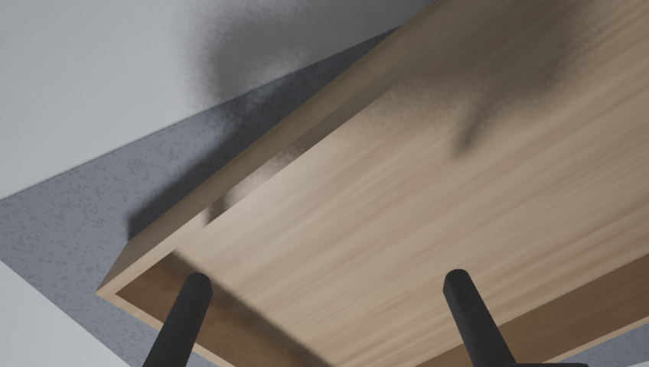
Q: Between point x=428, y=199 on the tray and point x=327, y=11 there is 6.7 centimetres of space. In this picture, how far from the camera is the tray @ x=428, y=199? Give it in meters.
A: Approximately 0.118m.
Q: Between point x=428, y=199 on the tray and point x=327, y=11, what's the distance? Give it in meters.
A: 0.067m.
